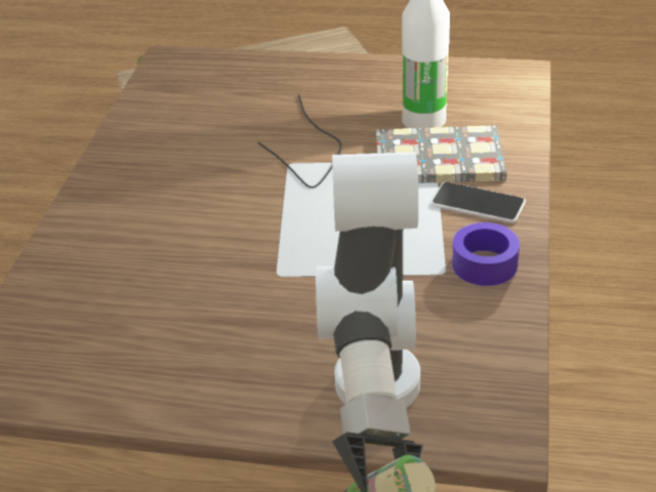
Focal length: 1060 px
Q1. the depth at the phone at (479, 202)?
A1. 1.91 m

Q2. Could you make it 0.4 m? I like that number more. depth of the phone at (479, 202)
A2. 1.91 m

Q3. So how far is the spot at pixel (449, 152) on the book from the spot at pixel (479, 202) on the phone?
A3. 0.16 m

